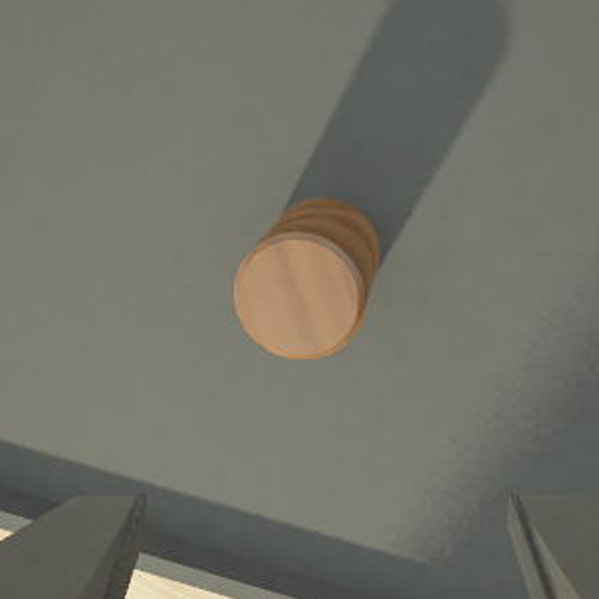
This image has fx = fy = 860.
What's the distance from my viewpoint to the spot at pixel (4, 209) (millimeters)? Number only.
238
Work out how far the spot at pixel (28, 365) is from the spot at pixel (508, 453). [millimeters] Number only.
139
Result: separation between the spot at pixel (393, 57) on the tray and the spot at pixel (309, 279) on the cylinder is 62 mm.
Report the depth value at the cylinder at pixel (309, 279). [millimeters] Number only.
185
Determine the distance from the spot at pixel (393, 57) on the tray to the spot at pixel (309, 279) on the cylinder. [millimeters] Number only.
62
